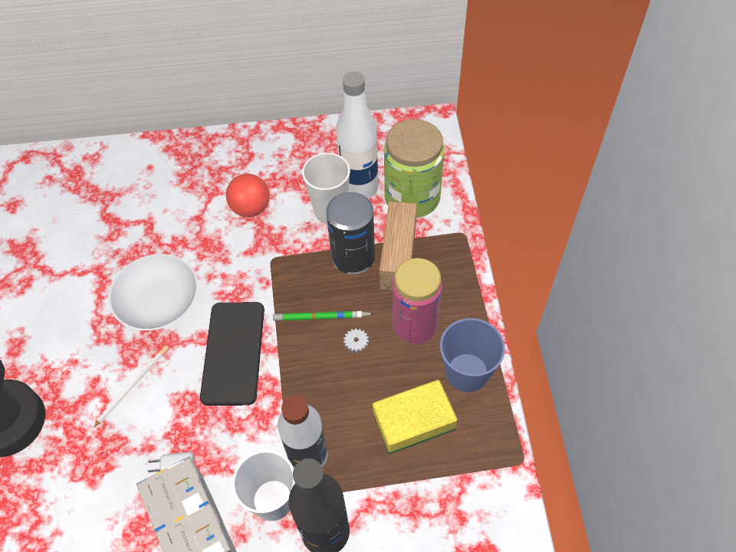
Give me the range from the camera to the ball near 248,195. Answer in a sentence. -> The camera is separated from the ball near 248,195 by 1147 mm.
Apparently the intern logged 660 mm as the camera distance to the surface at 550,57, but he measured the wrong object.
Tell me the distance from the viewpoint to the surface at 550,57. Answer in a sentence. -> The distance between the lens and the surface at 550,57 is 2722 mm.
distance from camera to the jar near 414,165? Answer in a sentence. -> The camera sees the jar near 414,165 at a depth of 1082 mm.
